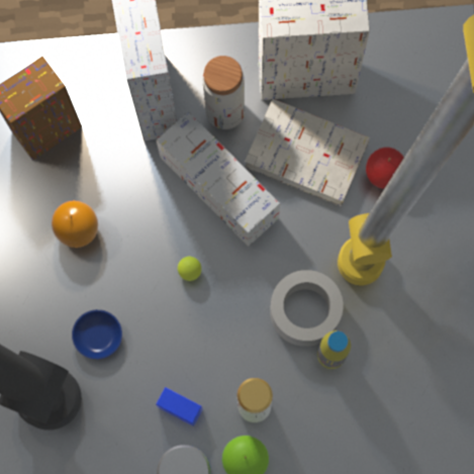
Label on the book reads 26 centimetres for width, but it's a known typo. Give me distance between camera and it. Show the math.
True size: about 17.5 cm
Opposite edges: (257, 132), (355, 171)
Apparent size = sqrt((355 - 257)^2 + (171 - 132)^2) = 105 px
Focal length: about 980 px
Depth = focal length * true size / apparent size = 980 * 17.5 / 105 = 163.3 cm
